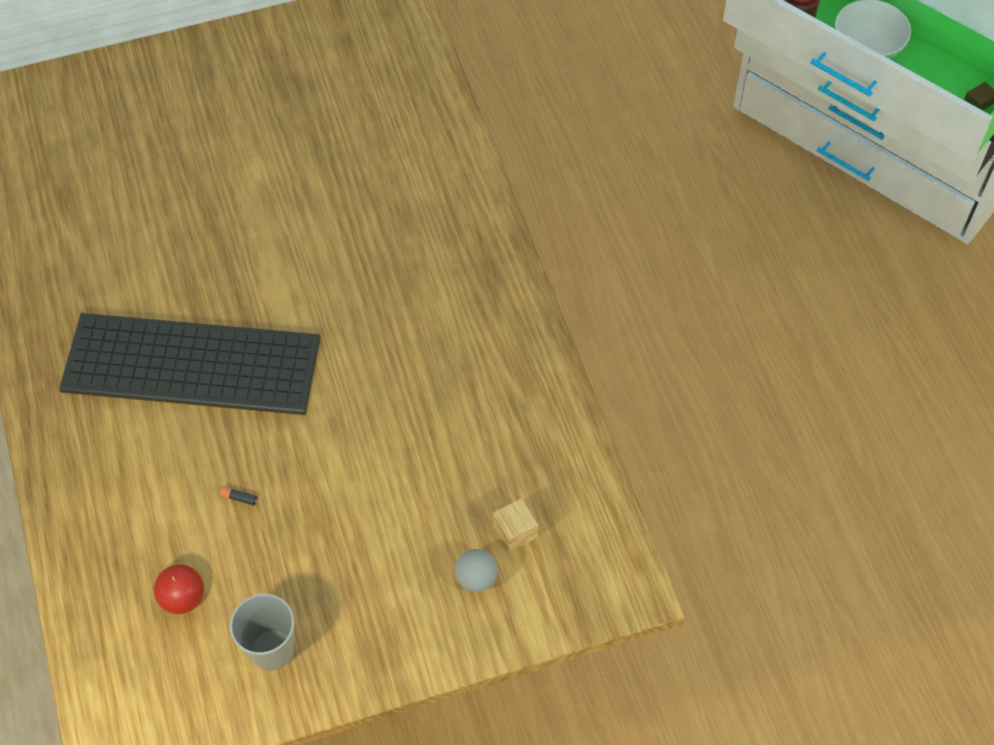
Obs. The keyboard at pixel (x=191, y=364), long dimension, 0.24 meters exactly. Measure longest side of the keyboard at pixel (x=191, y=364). 0.24 meters.
